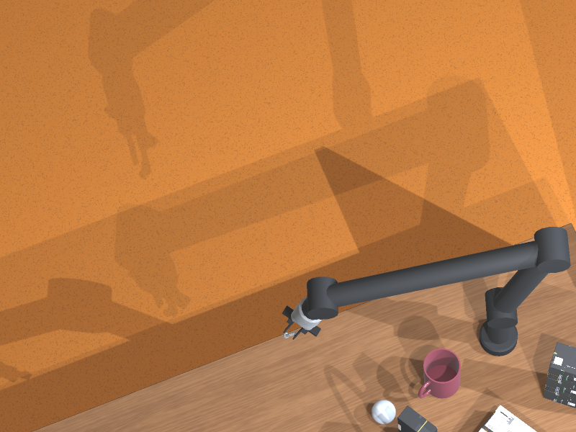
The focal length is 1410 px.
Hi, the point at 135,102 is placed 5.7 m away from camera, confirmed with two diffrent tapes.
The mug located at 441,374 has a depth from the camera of 4.25 m.
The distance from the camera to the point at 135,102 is 5.7 m.
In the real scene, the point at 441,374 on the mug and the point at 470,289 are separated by 0.29 m, point to point.
